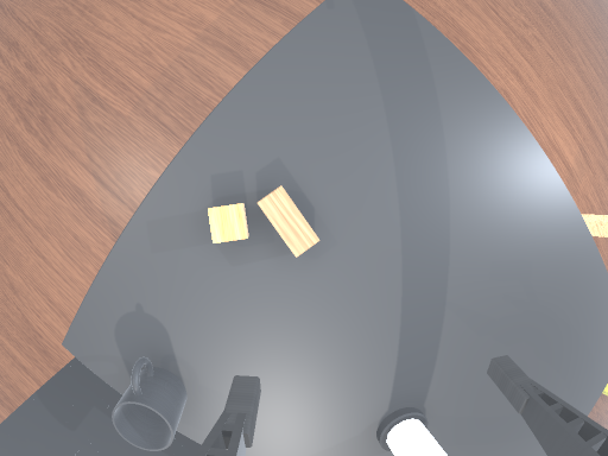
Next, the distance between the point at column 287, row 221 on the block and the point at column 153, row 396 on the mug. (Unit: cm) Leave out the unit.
27.3
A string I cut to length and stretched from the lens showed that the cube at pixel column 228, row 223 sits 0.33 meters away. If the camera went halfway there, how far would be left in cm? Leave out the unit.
16.5
